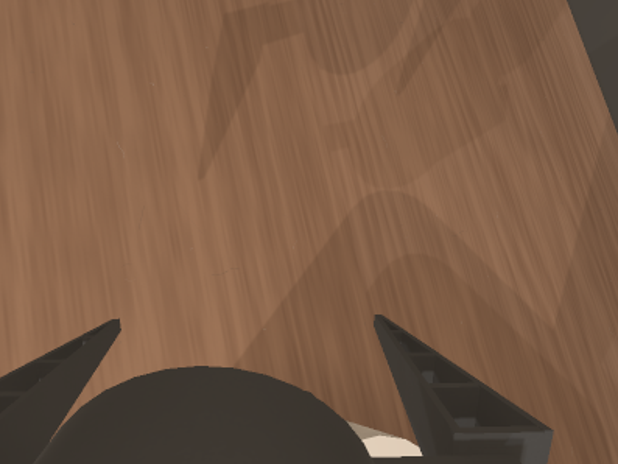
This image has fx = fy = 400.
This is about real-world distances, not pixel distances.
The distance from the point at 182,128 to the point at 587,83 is 39.6 centimetres.
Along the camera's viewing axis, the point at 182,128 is 21.8 centimetres out.
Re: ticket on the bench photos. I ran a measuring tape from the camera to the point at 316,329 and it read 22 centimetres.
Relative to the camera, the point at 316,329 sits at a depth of 22 centimetres.
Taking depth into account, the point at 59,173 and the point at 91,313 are 6.9 centimetres apart.
